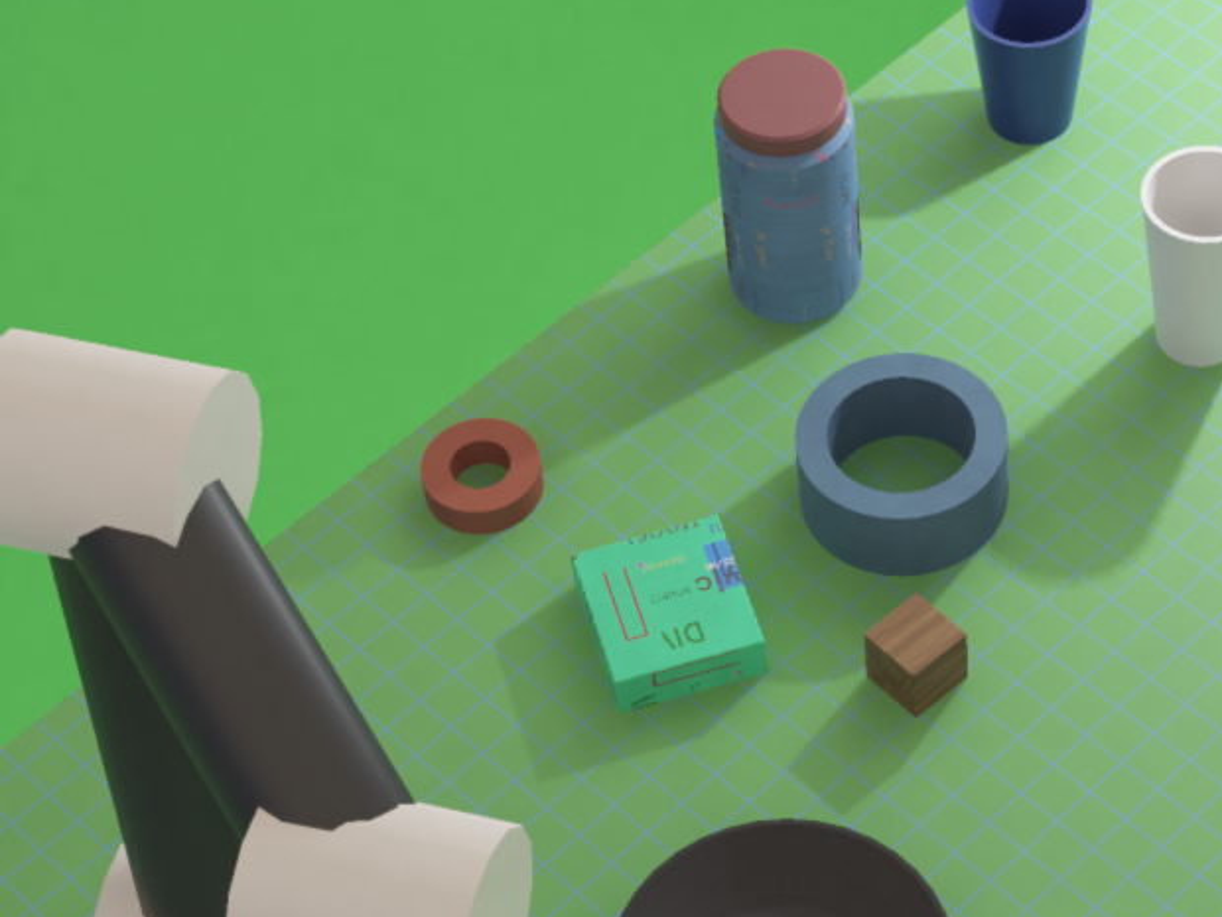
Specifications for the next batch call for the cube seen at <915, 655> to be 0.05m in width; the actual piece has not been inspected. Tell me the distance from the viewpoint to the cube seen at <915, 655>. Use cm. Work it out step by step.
True size ≈ 4.9 cm
Opposite edges: (877, 686), (953, 625)
Apparent size = √((953 - 877)² + (686 - 625)²) = 97 px
Focal length ≈ 3860 px
Depth = focal length · true size / apparent size = 3860 · 4.9 / 97 = 195.0 cm
